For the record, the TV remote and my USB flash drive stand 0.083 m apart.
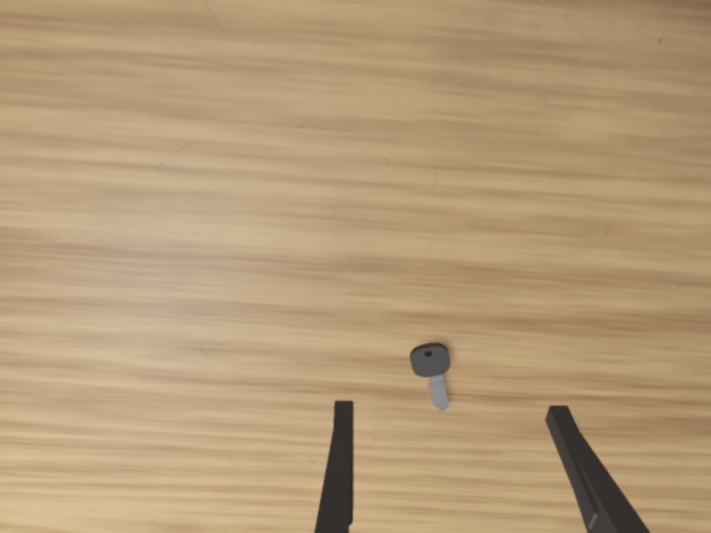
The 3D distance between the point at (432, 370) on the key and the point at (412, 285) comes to 0.051 m.
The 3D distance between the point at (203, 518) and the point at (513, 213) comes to 0.273 m.
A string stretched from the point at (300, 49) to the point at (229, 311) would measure 0.124 m.
